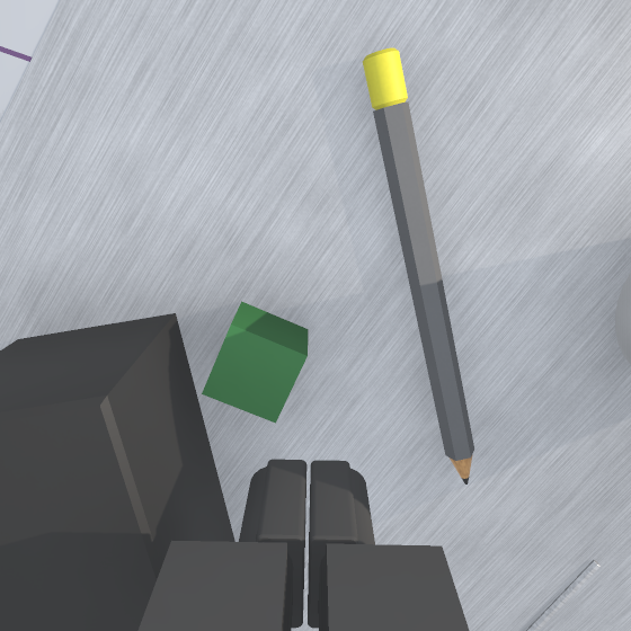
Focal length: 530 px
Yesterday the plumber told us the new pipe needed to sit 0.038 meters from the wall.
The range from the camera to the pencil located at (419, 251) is 0.154 meters.
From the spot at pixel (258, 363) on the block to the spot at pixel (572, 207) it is 0.104 meters.
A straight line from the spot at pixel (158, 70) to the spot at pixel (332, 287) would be 0.079 meters long.
